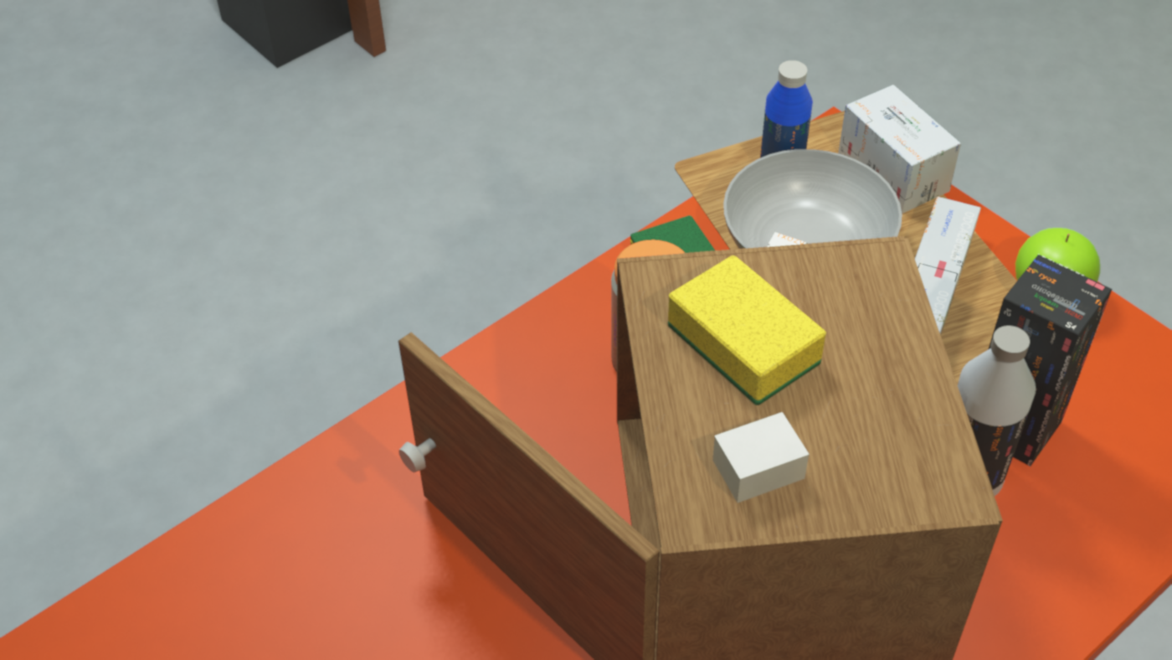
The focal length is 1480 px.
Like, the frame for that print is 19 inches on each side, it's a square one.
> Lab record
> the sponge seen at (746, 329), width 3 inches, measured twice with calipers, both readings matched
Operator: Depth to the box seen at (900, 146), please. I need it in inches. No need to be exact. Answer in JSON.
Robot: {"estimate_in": 59}
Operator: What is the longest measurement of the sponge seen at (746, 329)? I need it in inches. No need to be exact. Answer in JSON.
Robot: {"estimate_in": 4}
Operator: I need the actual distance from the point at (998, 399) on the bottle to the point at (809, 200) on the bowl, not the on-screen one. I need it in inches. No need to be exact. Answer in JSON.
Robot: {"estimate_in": 16}
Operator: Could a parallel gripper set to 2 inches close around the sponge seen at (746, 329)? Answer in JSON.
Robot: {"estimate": false}
